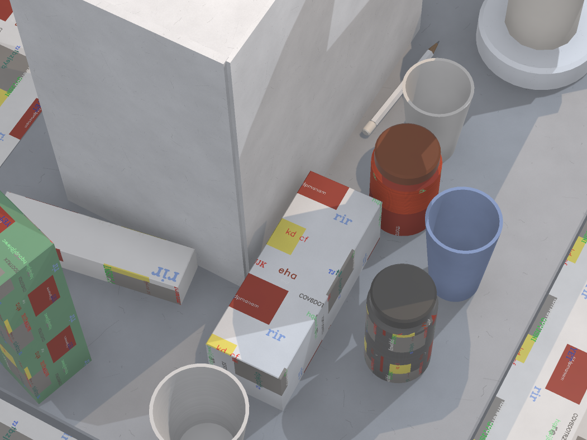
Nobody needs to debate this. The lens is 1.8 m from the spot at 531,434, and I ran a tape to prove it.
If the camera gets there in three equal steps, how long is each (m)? 0.6 metres
